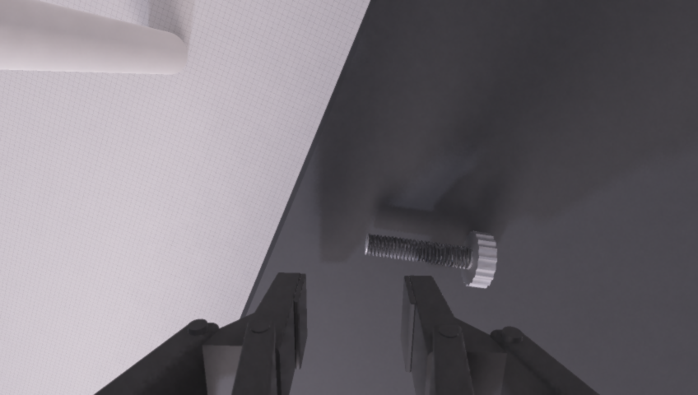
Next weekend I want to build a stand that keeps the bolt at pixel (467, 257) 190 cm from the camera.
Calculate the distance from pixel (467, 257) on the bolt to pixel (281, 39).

84.4 cm.

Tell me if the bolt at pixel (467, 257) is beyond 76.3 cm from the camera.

No.

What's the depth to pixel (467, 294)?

15.3 cm.

